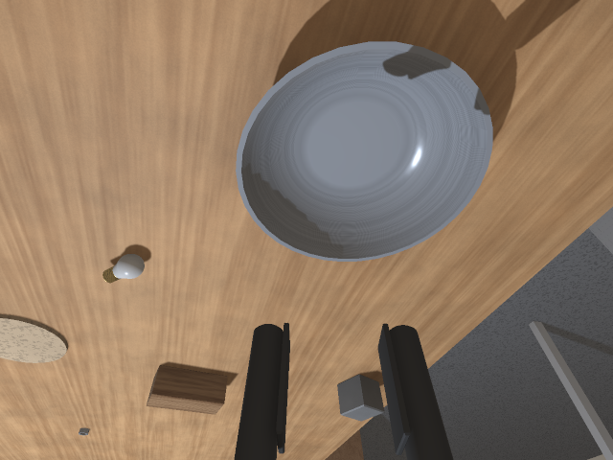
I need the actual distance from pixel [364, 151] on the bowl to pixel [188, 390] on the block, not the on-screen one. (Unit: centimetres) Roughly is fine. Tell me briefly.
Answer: It comes to 35cm.
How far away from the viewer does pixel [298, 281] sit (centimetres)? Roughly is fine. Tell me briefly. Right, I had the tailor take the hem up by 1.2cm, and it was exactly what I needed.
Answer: Looks like 32cm.
